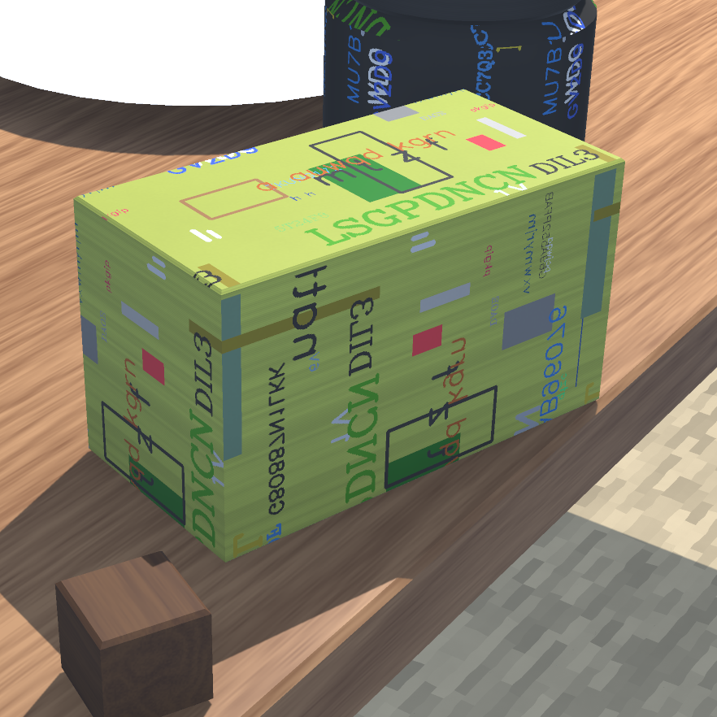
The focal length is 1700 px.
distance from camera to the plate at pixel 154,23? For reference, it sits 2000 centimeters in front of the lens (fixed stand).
About 74.2 centimeters, going by the photo. Is 2000 centimeters a typo?
